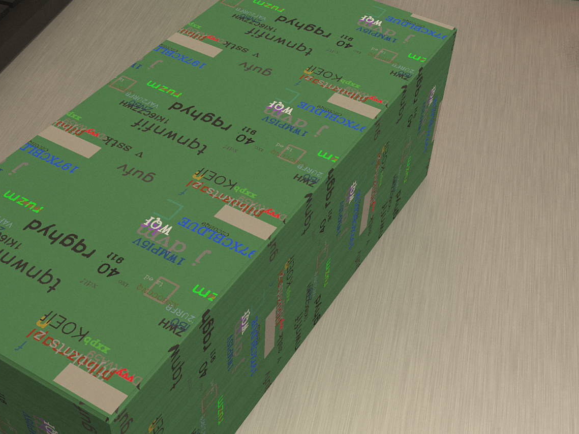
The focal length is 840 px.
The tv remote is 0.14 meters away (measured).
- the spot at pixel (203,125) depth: 0.245 meters
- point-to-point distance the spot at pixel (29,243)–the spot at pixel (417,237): 0.153 meters
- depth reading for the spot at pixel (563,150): 0.354 meters
